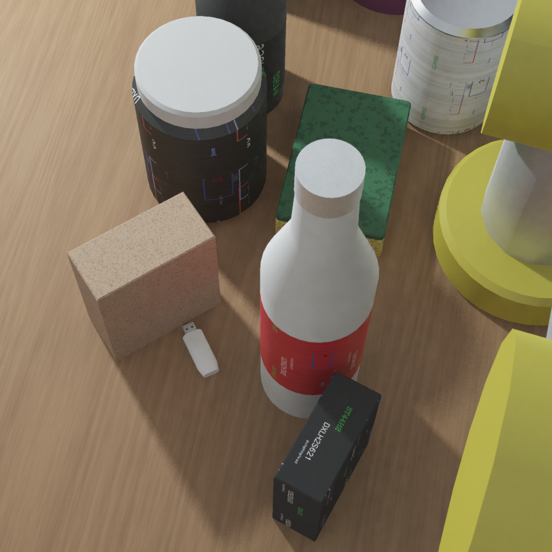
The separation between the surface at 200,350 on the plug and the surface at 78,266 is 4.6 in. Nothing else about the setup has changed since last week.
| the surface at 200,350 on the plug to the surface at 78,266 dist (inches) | 4.6 |
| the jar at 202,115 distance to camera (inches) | 26 |
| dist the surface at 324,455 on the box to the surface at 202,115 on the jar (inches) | 9 |
